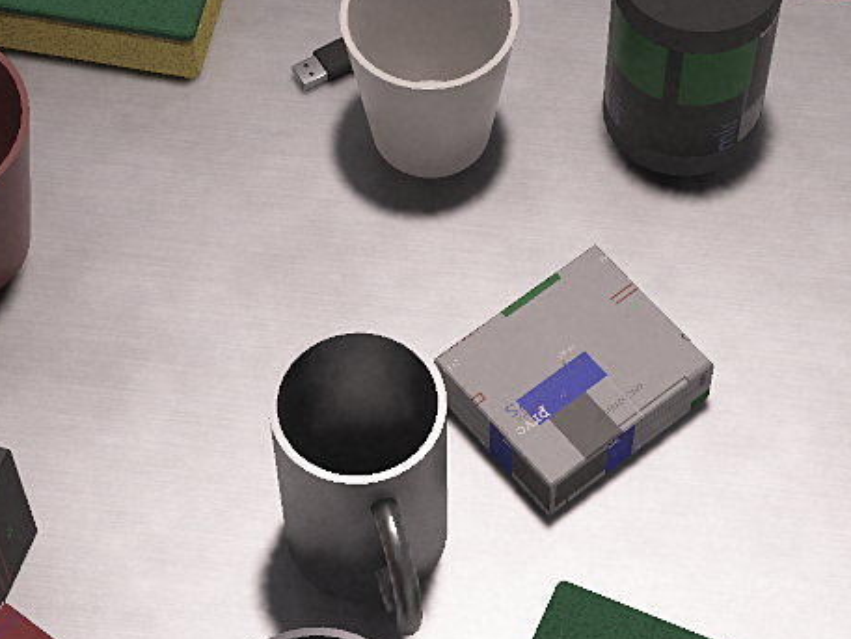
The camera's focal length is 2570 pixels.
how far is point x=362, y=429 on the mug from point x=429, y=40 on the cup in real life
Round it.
They're about 19 cm apart.
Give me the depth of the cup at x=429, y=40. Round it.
Depth: 112 cm.
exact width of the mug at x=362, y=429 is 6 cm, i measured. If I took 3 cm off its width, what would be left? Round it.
That would be 3 cm.
